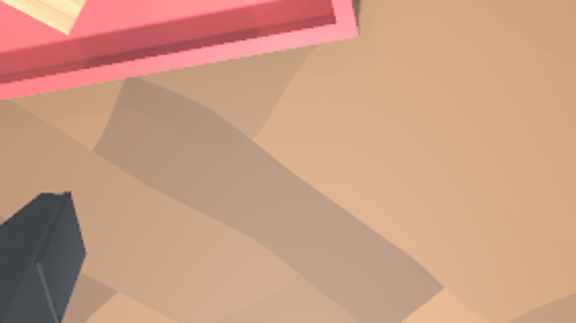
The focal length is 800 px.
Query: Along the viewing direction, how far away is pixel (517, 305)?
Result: 38.8 cm
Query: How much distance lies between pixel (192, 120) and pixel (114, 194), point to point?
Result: 5.6 cm
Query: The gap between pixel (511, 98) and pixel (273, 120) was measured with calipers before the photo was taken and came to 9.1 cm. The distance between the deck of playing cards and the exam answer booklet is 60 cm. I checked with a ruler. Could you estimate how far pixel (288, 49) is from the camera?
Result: 29.1 cm
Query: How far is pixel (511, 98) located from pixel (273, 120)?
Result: 9.1 cm
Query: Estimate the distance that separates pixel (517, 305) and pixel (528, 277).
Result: 2 cm
